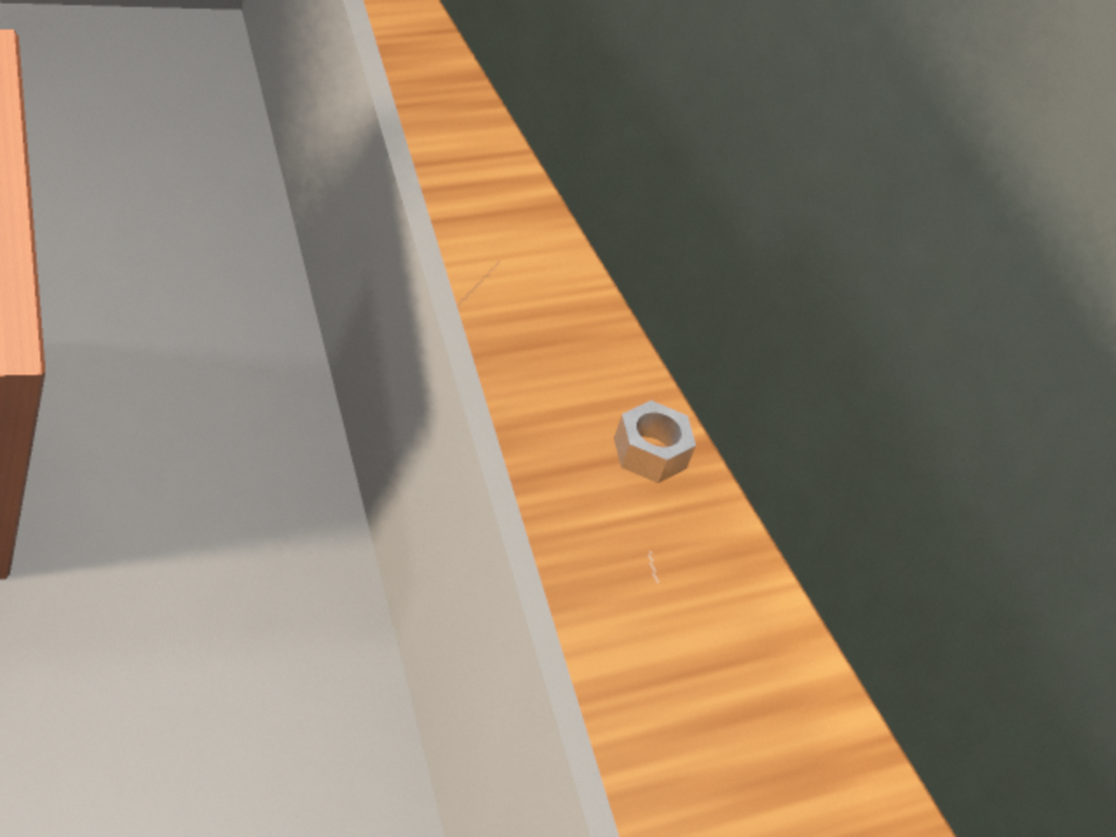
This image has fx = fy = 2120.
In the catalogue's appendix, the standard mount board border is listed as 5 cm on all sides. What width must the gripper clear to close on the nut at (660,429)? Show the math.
Distance from the camera ~ 48.6 cm
Endpoints: (617, 425), (689, 456)
Size in pixels = sqrt((689 - 617)**2 + (456 - 425)**2) = 78 px
Actual size = distance from the camera * size in pixels / focal length = 48.6 * 78 / 2120 = 1.8 cm
